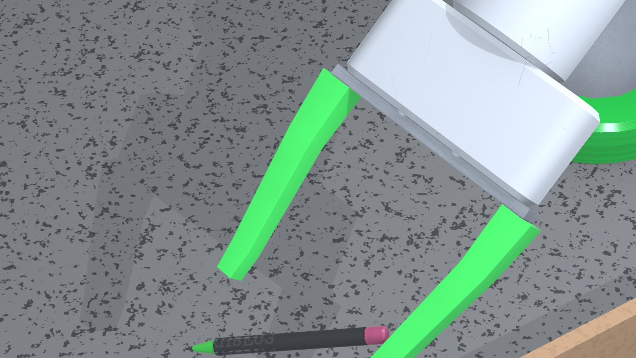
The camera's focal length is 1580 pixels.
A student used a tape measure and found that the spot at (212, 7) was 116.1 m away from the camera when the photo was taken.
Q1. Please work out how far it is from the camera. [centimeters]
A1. Roughly 116.1 cm. The 116.1 m figure must have the wrong number or unit.

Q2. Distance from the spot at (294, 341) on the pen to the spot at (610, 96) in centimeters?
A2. 35.9 cm

